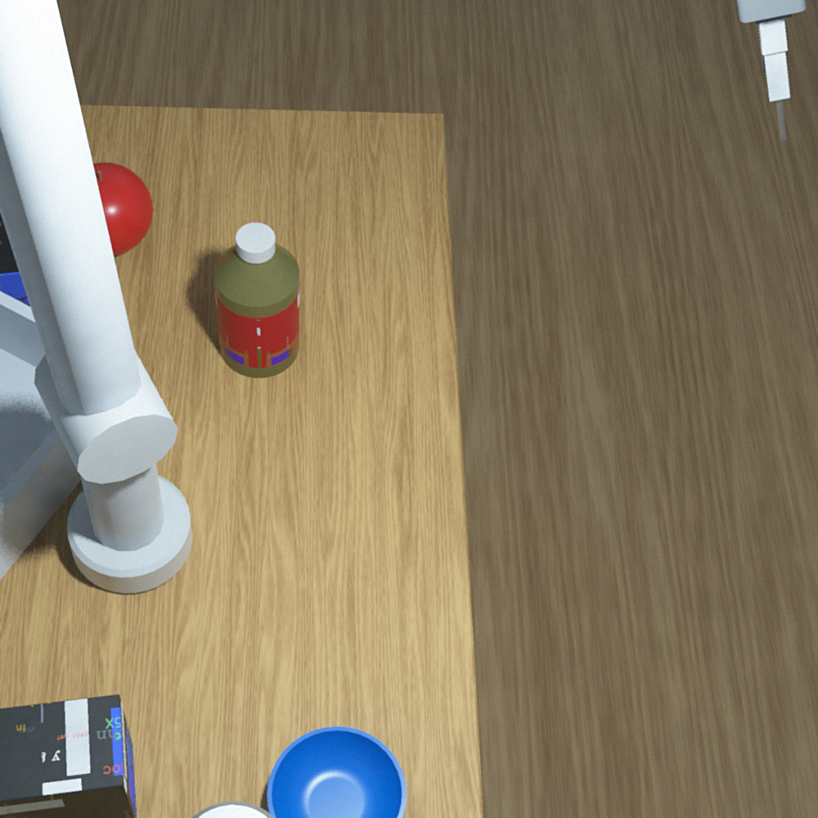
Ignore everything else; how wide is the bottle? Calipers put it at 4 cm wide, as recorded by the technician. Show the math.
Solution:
Physical size = 4.0 cm (your figure)
Answer: 4.0 cm
